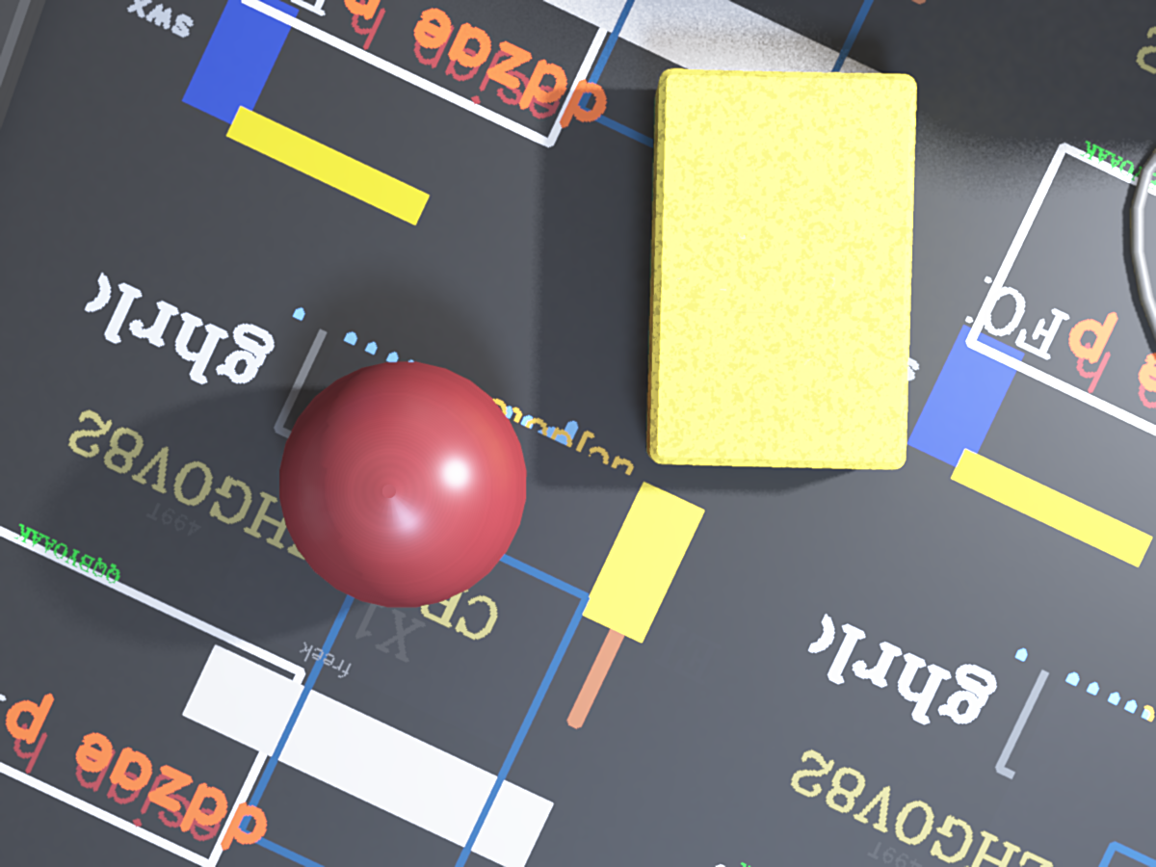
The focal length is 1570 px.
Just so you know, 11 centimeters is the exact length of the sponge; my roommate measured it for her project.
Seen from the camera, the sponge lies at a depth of 43.9 centimeters.
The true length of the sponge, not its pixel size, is 11 centimeters.
